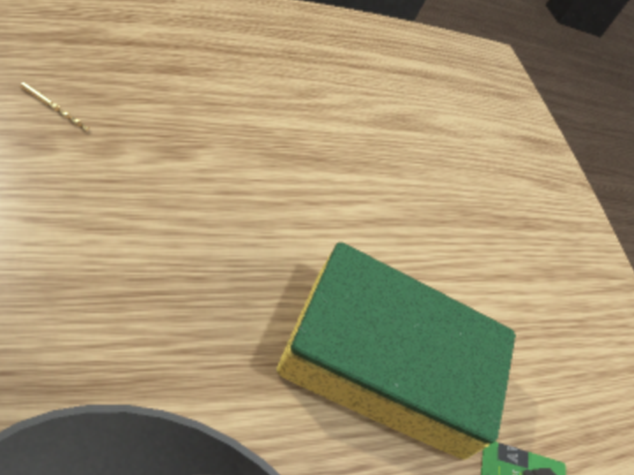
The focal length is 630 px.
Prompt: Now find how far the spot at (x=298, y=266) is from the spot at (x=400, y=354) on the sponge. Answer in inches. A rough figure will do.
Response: about 3in

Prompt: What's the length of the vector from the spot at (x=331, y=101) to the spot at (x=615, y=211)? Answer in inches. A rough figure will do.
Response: about 81in

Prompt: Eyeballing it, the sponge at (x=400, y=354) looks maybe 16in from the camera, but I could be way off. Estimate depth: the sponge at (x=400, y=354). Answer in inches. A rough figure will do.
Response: about 11in

